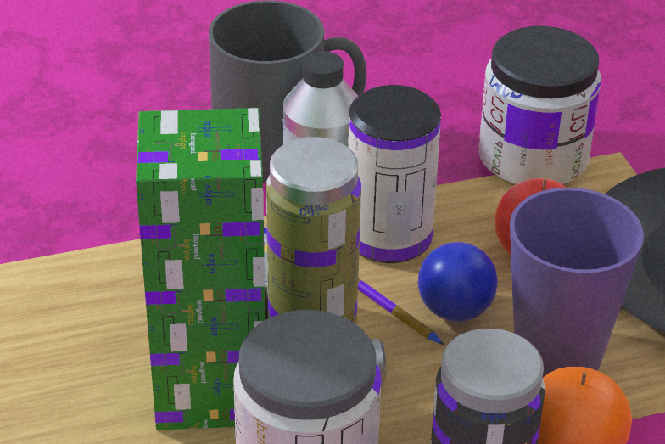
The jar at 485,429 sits 942 millimeters from the camera.
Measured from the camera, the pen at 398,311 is 1152 millimeters away.
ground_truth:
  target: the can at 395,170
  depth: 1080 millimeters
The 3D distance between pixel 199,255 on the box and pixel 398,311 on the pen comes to 213 millimeters.
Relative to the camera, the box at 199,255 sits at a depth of 920 millimeters.
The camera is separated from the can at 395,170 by 1080 millimeters.
